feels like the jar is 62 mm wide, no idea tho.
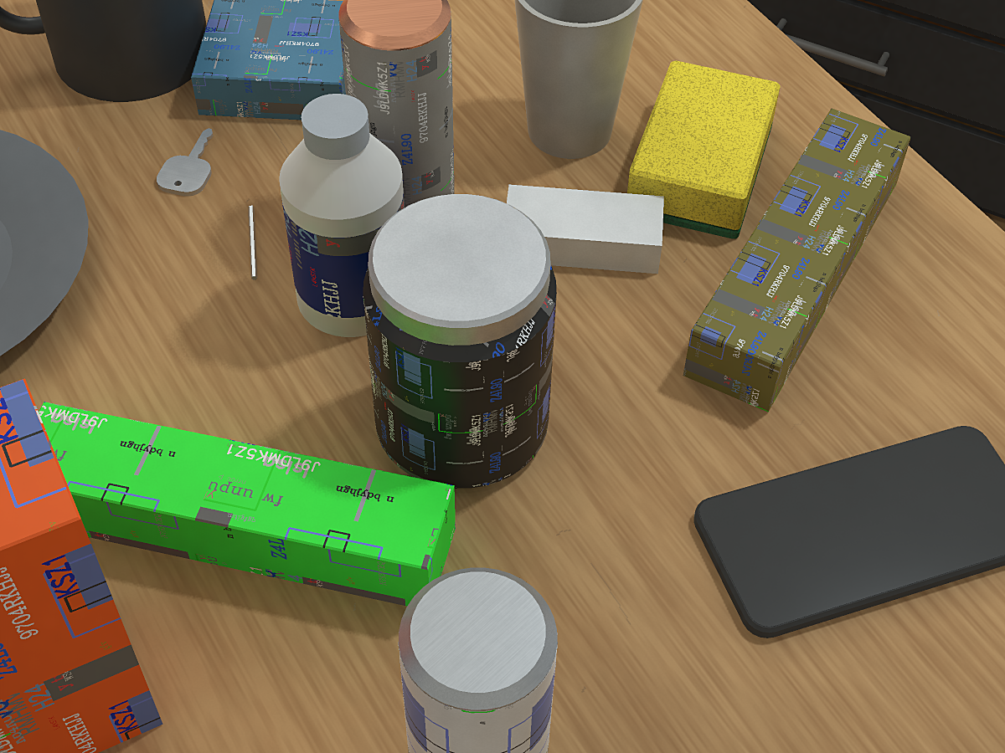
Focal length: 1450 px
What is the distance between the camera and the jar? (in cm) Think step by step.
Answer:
Real size ≈ 7.9 cm
Opposite edges: (368, 341), (553, 341)
Size in the image = 553 − 368 = 185 px
Distance from the camera = focal length × real size ÷ size in the image = 1450 × 7.9 ÷ 185 = 61.9 cm
